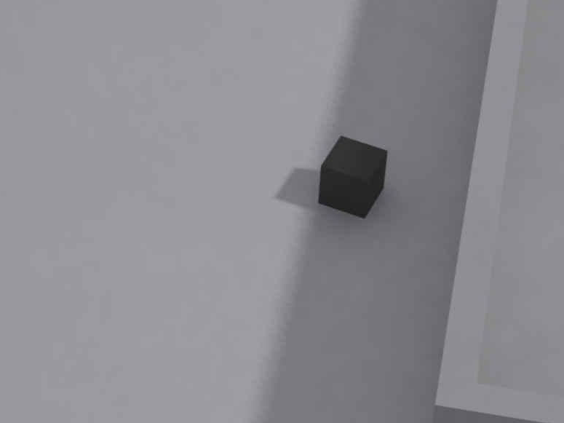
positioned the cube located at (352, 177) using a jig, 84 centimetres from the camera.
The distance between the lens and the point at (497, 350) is 79.2 centimetres.
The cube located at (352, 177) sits 84 centimetres from the camera.
